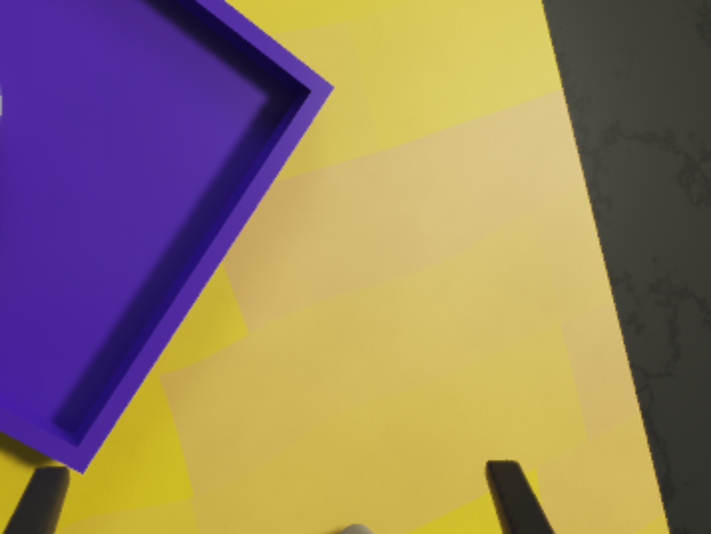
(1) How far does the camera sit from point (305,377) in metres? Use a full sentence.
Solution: The depth at point (305,377) is 0.286 m.
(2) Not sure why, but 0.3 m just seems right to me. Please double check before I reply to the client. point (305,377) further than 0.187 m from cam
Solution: yes
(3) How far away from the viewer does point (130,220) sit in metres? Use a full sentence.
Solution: The depth at point (130,220) is 0.252 m.
